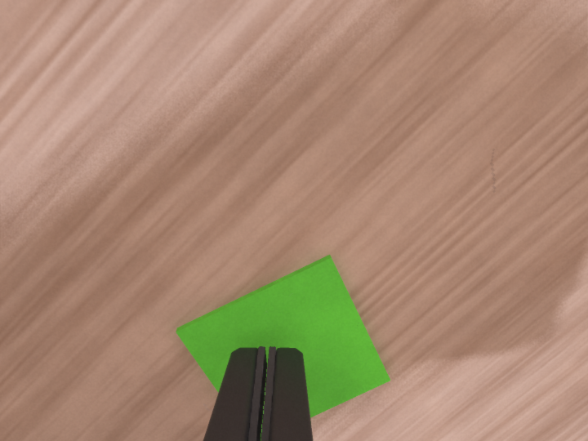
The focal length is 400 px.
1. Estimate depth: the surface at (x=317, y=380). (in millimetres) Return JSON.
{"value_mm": 115}
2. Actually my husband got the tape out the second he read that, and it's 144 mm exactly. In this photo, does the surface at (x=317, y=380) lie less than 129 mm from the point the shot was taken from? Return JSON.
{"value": false}
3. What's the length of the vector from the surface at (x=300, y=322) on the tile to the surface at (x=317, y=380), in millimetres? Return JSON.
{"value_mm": 26}
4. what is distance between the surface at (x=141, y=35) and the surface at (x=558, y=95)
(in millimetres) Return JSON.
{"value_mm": 123}
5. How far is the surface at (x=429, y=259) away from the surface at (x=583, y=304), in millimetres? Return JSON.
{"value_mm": 67}
